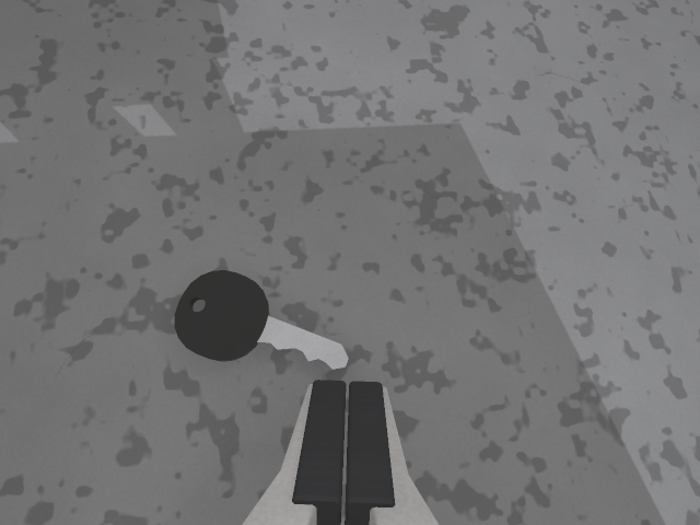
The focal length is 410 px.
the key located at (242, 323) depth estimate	10.8 cm.
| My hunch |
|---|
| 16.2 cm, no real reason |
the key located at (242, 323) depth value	10.8 cm.
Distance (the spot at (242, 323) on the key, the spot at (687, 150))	16.4 cm.
